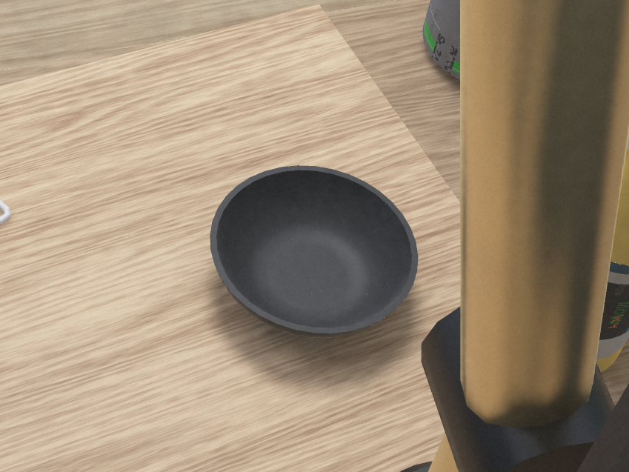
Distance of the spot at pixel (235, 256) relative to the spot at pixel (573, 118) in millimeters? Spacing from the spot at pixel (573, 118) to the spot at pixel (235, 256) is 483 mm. 483 mm
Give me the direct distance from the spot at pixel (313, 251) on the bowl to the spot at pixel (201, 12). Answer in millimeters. approx. 1444 mm
